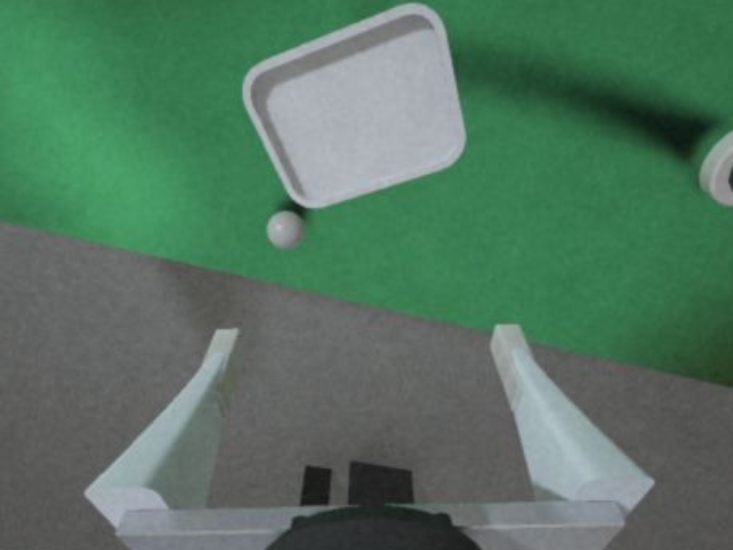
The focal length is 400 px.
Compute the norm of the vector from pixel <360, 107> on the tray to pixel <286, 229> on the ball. Approximately 14.6 cm
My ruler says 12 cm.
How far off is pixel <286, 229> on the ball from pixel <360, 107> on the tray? 12 cm
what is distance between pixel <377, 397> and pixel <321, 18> Approximately 164.5 cm
